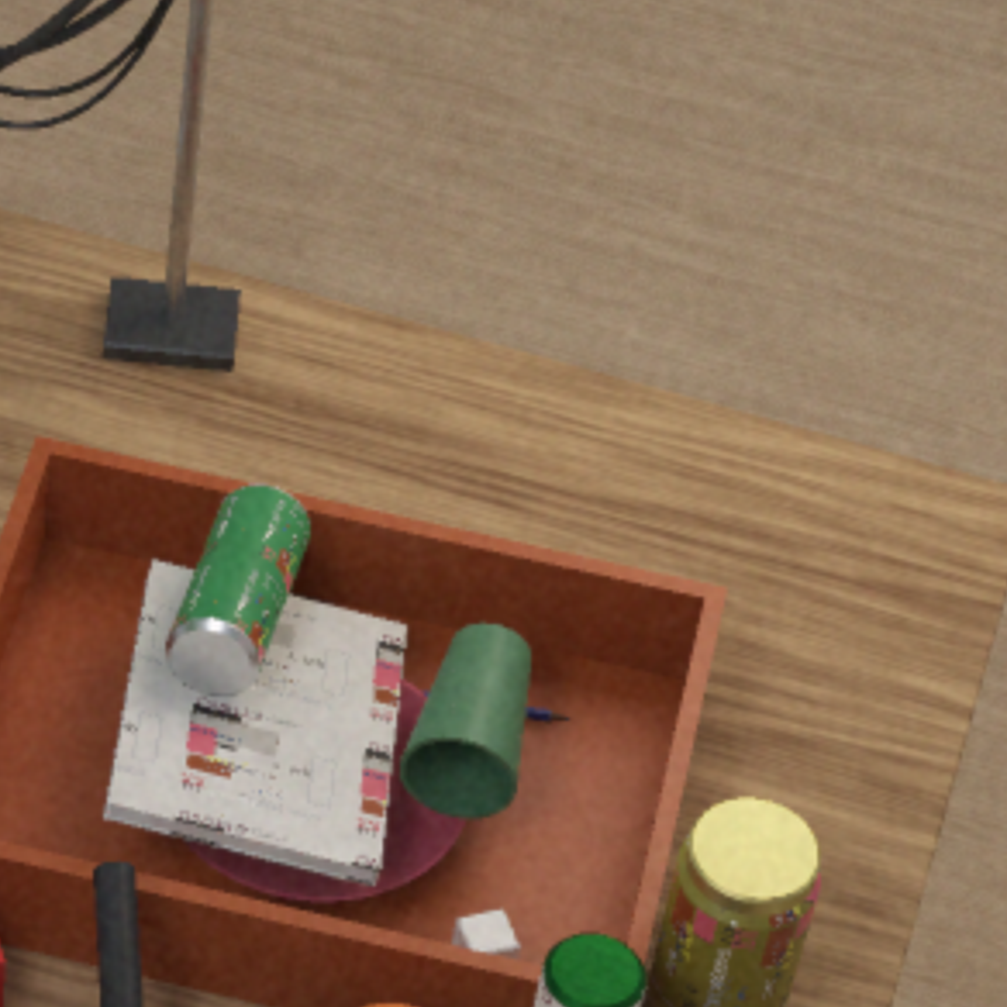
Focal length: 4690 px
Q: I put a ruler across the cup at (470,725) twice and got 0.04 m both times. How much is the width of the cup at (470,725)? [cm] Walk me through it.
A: Physical size ≈ 4.0 cm (your figure)
Answer: 4.0 cm
